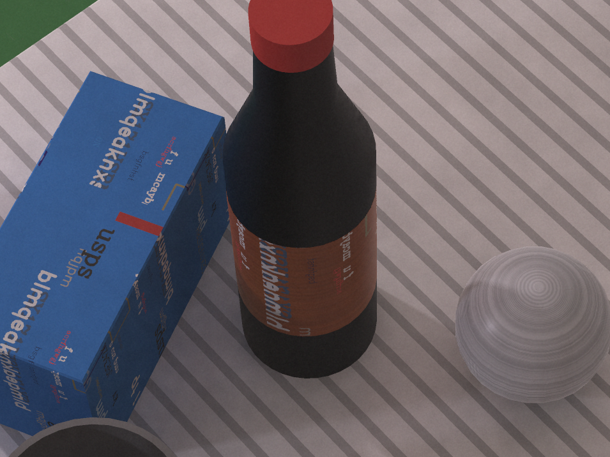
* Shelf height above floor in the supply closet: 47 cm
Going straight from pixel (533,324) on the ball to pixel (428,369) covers 7.6 cm.
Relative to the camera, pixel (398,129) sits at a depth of 100.2 cm.
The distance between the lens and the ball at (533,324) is 87.7 cm.
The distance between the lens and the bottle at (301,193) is 81.1 cm.
